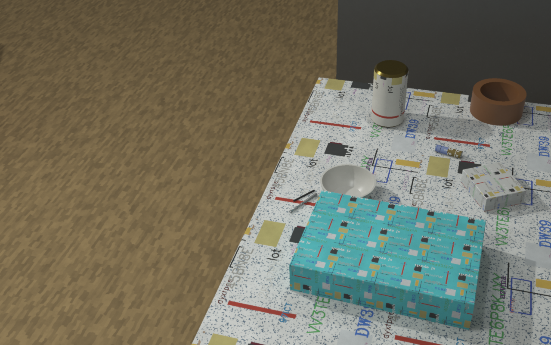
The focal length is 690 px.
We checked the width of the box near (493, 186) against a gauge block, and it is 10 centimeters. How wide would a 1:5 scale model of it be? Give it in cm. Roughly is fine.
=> 2 centimeters
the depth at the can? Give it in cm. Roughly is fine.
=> 159 centimeters
